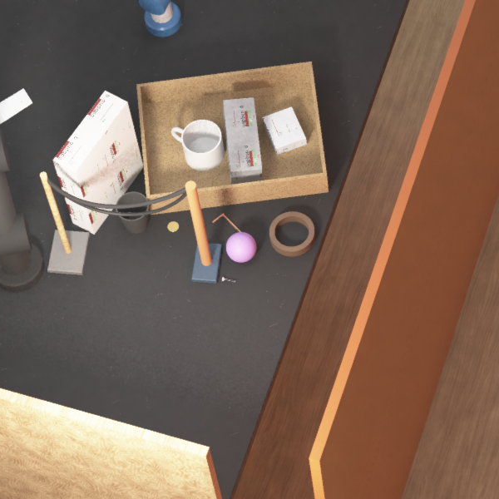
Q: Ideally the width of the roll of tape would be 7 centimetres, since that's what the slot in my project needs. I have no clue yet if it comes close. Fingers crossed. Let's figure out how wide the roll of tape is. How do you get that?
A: Depth ≈ 480.4 cm
Edges: (269, 234), (314, 234)
Apparent size = 314 − 269 = 45 px
Focal length ≈ 2190 px
Physical size = depth × apparent size ÷ focal length = 480.4 × 45 ÷ 2190 = 9.9 cm
